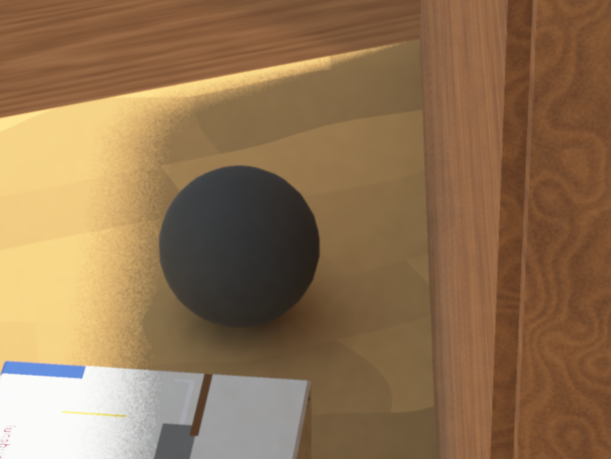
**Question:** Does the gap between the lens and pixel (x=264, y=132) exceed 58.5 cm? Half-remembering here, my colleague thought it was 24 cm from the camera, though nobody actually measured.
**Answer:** yes

